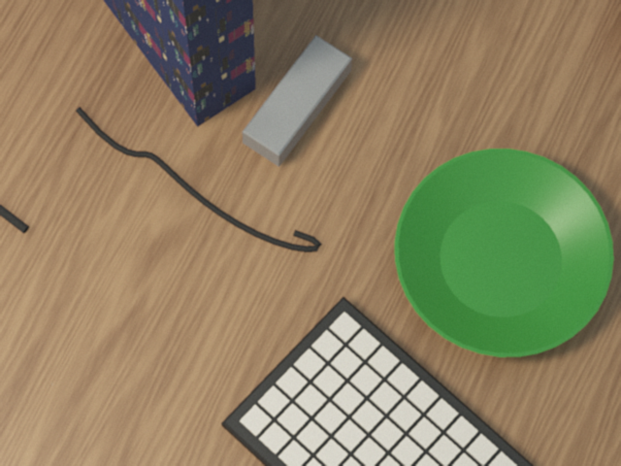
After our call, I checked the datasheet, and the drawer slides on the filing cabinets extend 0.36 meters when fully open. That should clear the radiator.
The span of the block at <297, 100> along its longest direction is 0.1 meters.
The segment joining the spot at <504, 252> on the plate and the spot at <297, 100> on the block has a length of 0.19 meters.
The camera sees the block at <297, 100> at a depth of 1.38 meters.
